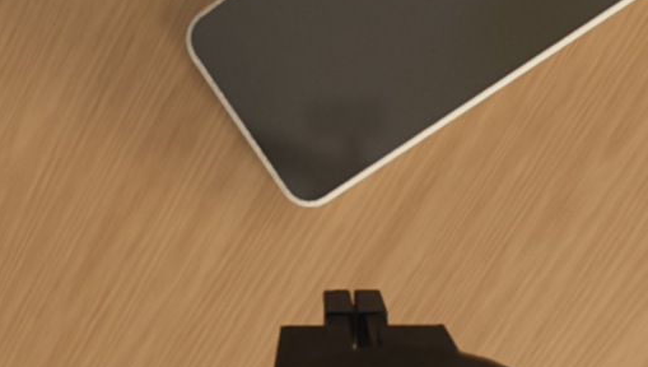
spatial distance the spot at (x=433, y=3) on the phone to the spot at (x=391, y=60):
2 cm
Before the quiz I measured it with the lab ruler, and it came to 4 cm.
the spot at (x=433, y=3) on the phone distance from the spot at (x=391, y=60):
4 cm
